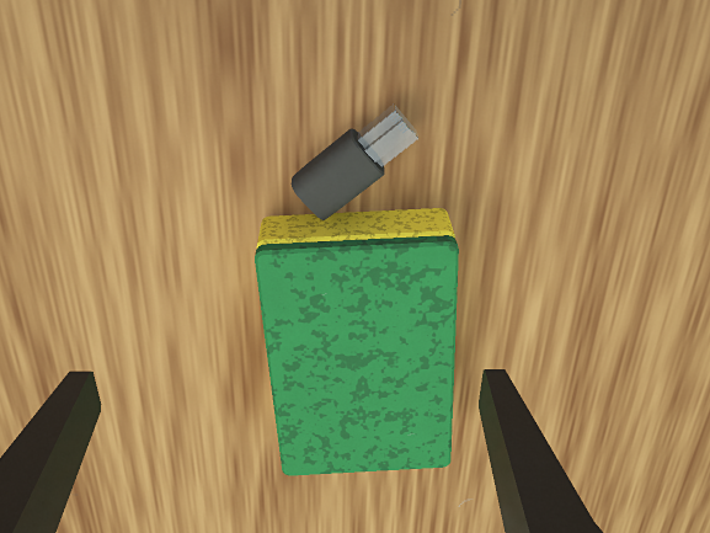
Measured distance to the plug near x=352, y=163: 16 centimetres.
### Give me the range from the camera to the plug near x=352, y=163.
16 centimetres.

